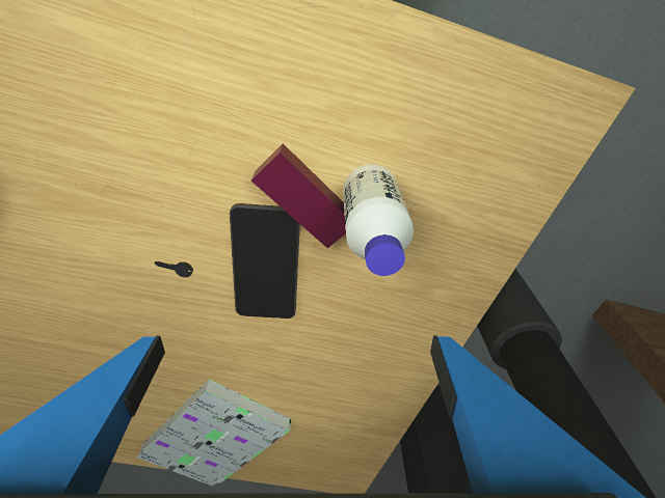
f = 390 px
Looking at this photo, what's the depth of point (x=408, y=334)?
Point (x=408, y=334) sits about 52cm away.

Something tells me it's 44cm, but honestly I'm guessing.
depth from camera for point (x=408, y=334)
Maybe 52cm.

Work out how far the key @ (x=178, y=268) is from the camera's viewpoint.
Somewhere near 46cm.

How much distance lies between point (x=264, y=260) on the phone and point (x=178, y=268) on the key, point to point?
Roughly 10cm.

